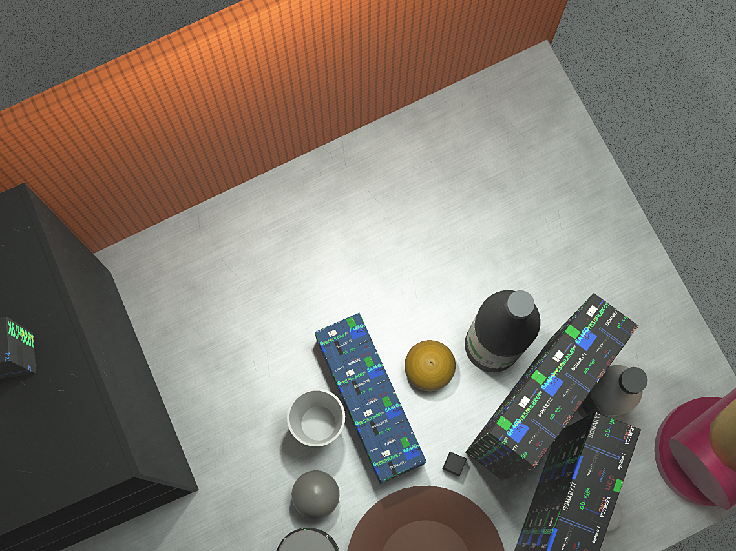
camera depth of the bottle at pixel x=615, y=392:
1.47 meters
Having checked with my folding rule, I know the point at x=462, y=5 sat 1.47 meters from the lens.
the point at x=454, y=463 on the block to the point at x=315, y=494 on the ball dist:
0.19 meters
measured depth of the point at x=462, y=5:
1.47 meters
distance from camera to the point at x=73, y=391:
1.21 meters
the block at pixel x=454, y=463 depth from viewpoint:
1.6 meters
